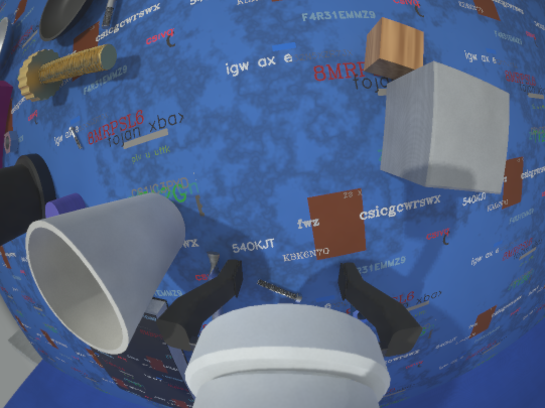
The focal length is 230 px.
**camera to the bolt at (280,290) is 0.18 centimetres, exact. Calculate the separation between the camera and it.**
It looks closer to 17 centimetres, so I'd double-check that 0.18 centimetres.

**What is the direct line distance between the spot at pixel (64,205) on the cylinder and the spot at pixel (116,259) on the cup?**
13 centimetres

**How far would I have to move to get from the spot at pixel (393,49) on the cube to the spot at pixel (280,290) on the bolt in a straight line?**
18 centimetres

